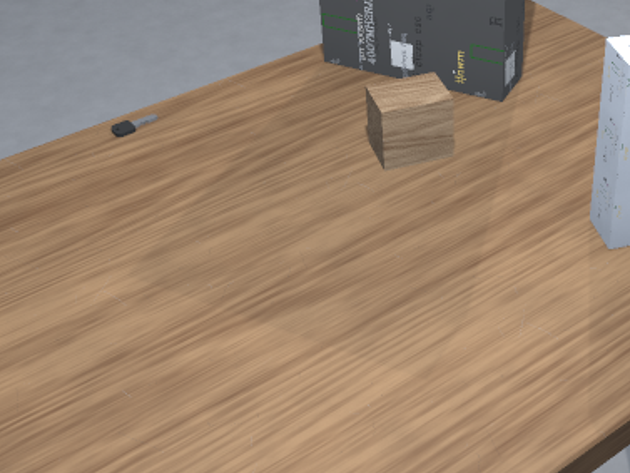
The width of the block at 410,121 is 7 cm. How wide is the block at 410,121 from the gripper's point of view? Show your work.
Real size = 7.0 cm (given)
No estimate is needed, so the answer is 7.0 cm.
